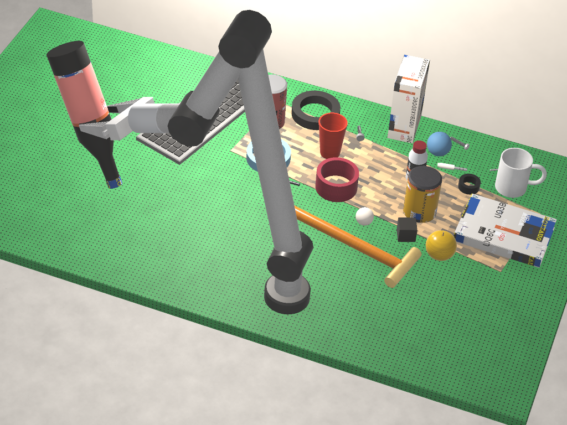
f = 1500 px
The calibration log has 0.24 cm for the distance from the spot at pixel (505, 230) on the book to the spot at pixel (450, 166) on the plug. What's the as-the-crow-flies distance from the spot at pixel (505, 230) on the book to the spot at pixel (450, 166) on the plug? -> Roughly 0.24 m. The 0.24 cm figure must have the wrong number or unit.
